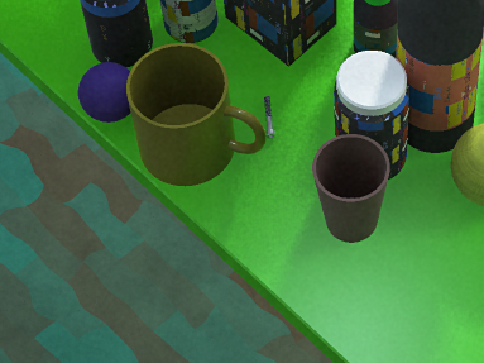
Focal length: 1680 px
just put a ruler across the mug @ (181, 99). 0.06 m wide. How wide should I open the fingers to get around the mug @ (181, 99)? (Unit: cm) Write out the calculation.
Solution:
True span = 6.0 cm (given)
No estimate is needed, so the answer is 6.0 cm.
